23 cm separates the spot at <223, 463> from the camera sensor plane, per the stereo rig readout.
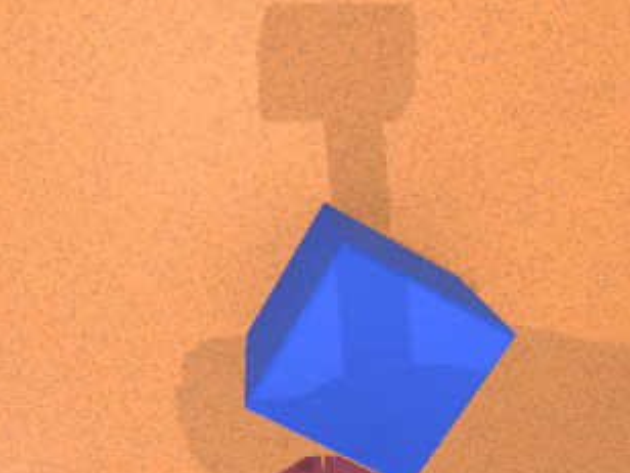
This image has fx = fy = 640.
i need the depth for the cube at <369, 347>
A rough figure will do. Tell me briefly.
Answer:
17 cm.
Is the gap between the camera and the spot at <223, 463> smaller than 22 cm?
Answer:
Nope
